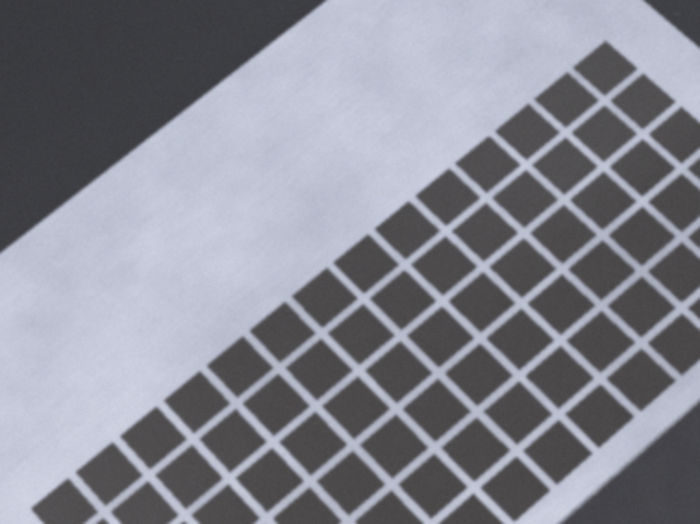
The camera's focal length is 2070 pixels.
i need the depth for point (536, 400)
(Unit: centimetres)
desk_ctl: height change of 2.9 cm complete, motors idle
68.4
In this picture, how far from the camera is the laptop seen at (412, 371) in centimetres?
69.2
